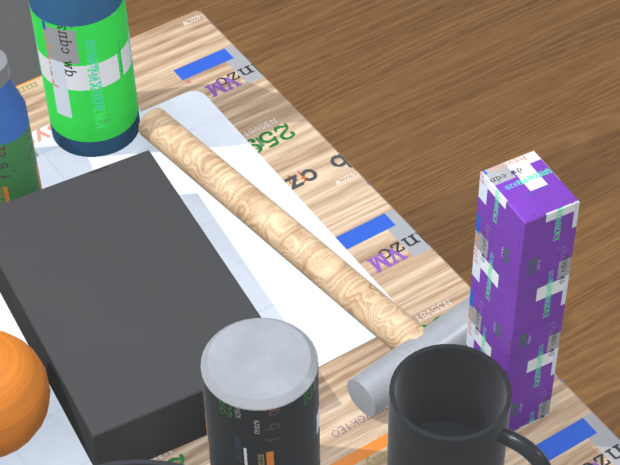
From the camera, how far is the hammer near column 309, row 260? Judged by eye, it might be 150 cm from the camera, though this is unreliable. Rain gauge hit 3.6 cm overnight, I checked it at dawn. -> 110.7 cm
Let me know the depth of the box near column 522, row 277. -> 92.5 cm
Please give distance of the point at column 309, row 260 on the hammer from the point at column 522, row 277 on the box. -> 21.8 cm
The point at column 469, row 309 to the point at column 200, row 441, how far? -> 18.8 cm
